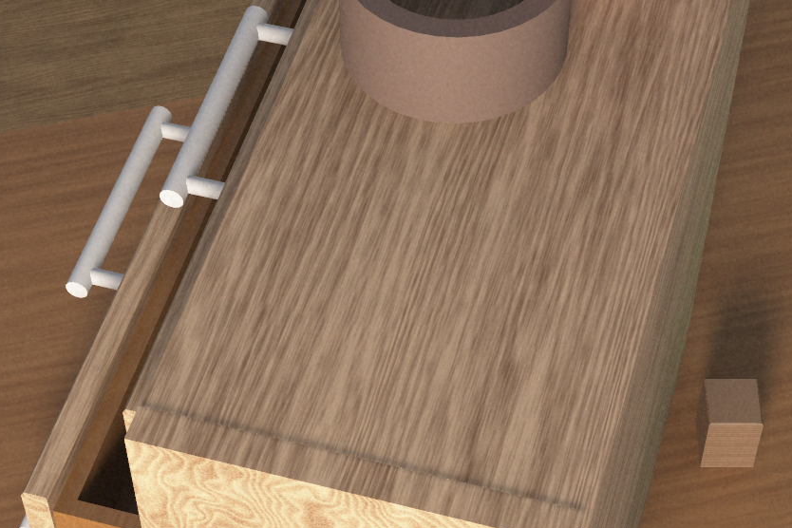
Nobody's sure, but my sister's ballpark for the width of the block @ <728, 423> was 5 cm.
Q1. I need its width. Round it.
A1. I'd put it at 4 cm.

